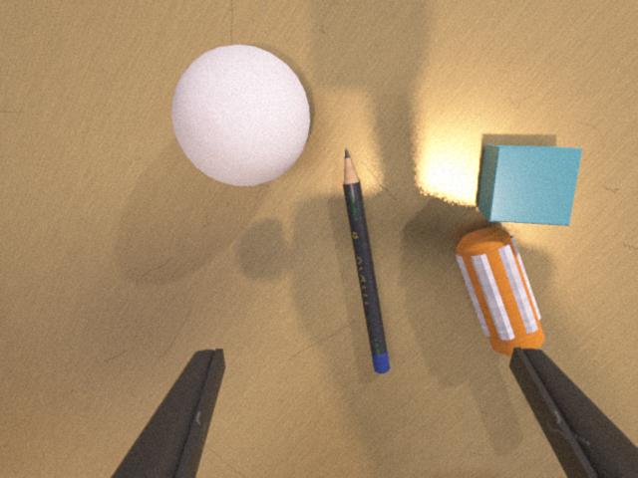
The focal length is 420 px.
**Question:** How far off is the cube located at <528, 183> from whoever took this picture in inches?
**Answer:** approx. 5.5 inches

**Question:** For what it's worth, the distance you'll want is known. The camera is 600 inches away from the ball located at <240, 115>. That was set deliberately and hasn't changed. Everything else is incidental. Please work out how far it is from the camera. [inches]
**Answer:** That 600 inches doesn't fit this picture. I'd estimate 5.1 inches.

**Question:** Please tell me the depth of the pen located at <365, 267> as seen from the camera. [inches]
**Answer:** approx. 6.9 inches

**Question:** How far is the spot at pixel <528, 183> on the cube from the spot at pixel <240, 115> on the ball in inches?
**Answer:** approx. 3.8 inches

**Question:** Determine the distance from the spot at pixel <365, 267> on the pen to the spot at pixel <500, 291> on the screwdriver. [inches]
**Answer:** approx. 2.1 inches

